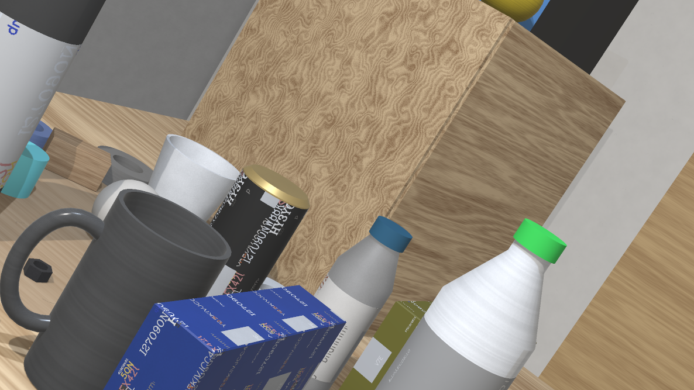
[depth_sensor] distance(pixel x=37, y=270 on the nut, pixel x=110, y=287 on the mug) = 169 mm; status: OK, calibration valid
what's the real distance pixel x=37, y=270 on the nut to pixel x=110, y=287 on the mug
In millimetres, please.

169 mm.

